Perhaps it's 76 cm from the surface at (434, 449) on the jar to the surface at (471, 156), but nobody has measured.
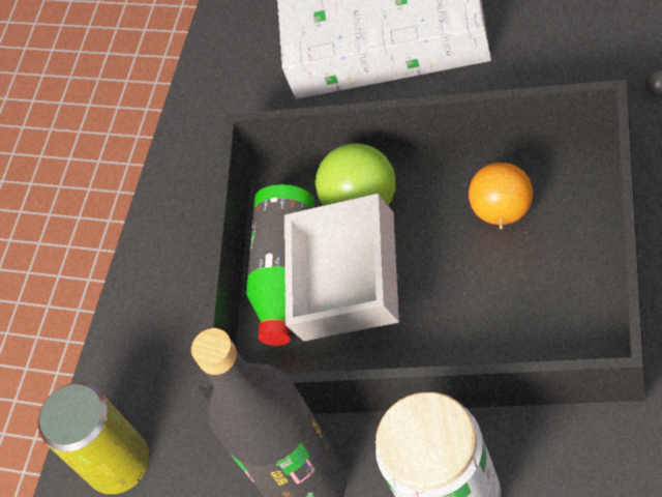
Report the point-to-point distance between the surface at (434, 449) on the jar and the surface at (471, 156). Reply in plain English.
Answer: Around 39.6 cm.
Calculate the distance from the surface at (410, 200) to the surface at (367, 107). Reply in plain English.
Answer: About 10.4 cm.
